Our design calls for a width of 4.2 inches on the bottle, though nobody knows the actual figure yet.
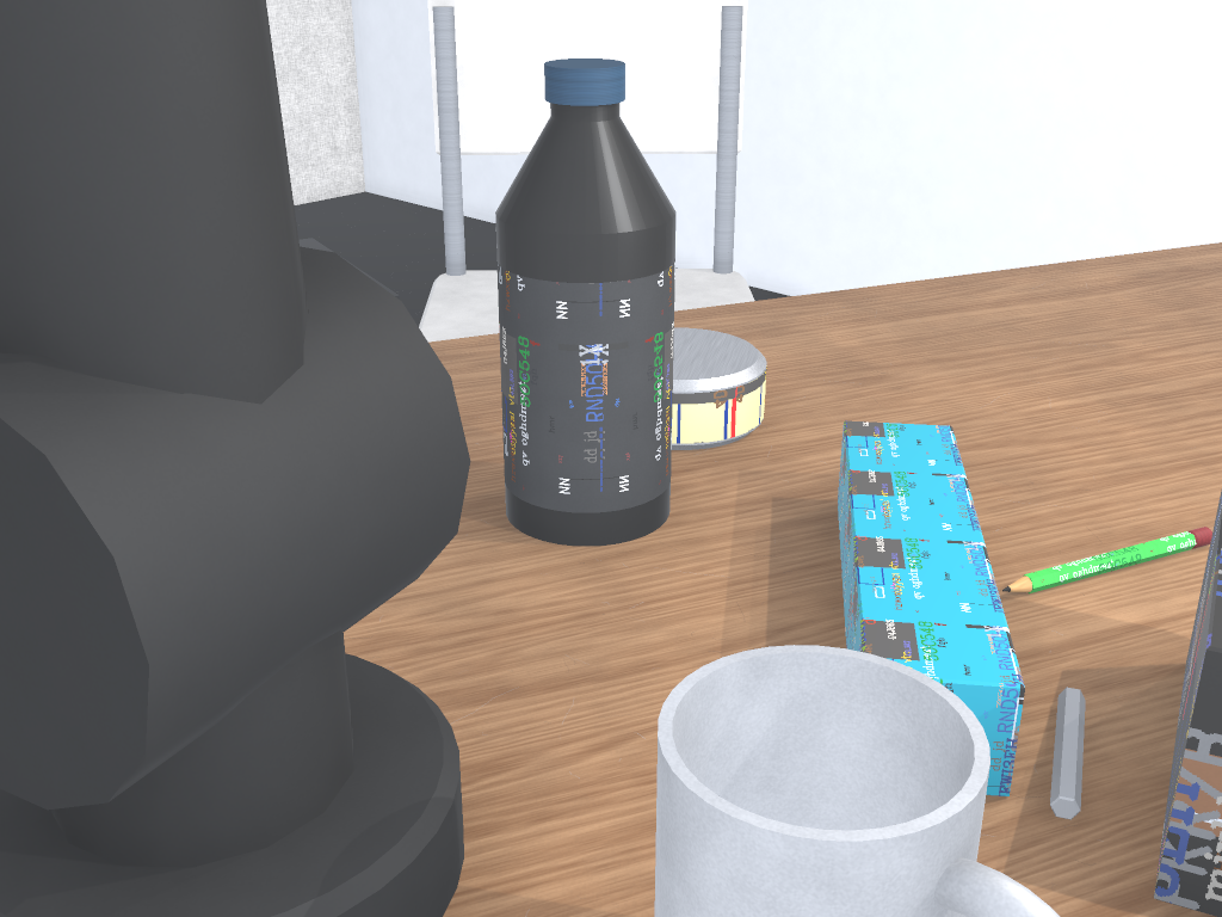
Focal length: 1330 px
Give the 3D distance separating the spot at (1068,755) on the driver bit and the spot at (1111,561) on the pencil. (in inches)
5.4 inches
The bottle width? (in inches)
2.6 inches
